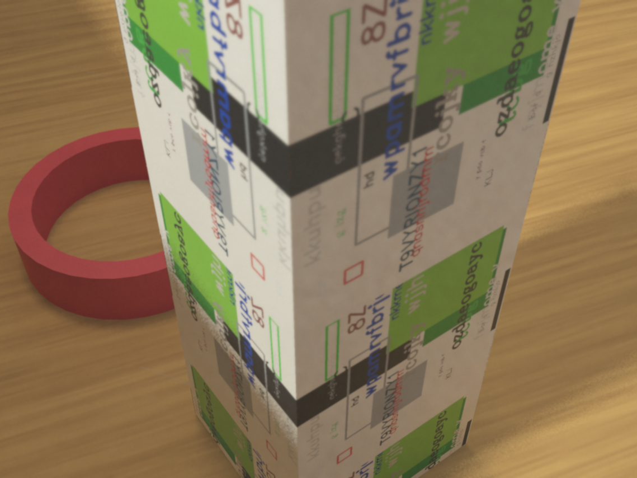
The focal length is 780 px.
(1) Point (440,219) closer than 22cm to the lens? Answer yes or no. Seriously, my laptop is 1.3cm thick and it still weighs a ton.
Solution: Yes
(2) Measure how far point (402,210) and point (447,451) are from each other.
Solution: About 13cm
